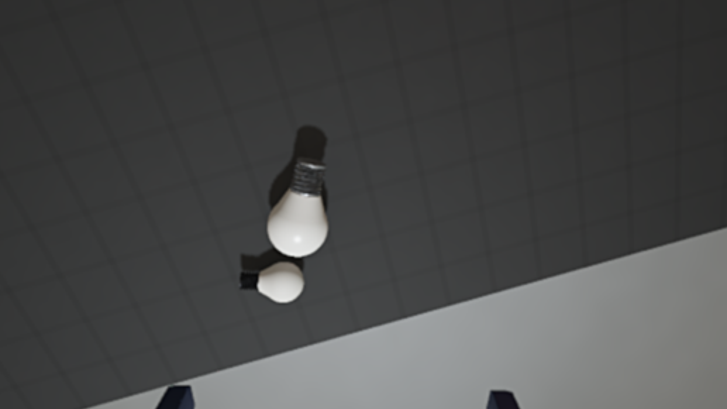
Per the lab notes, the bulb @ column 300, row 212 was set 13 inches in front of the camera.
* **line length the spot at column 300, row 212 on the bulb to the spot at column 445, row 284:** 7 inches
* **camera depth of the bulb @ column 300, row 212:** 13 inches
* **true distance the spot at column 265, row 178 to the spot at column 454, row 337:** 49 inches
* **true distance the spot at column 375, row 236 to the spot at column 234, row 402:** 52 inches
